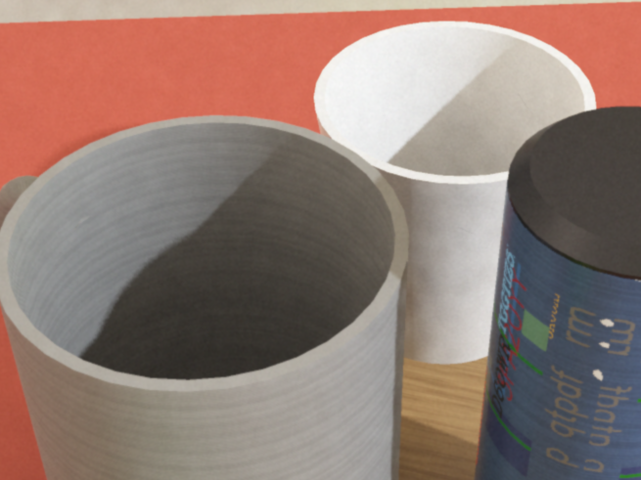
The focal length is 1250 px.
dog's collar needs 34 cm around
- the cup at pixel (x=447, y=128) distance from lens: 40 cm.
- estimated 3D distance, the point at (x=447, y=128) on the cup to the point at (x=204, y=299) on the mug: 11 cm.
